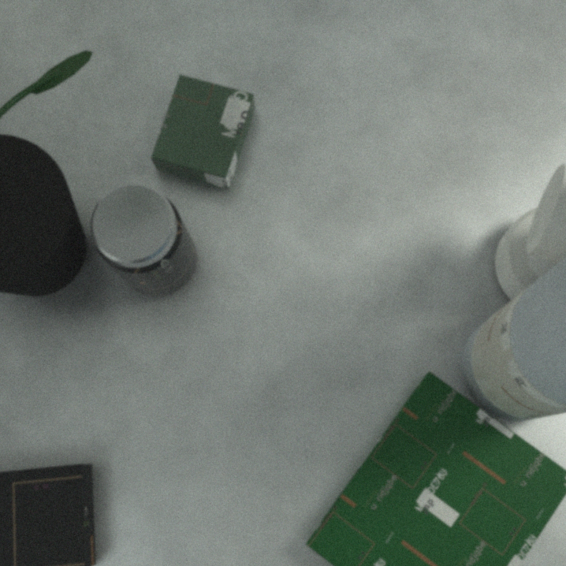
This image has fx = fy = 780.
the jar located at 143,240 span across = 0.063 m
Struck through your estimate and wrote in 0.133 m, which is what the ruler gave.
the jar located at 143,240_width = 0.133 m
